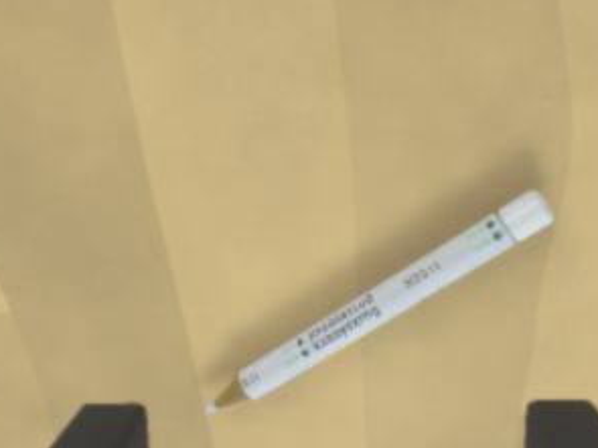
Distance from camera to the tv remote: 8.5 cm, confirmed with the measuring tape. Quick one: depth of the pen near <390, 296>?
15.1 cm
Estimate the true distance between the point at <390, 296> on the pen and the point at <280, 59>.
5.9 cm
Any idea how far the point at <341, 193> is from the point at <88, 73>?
5.9 cm
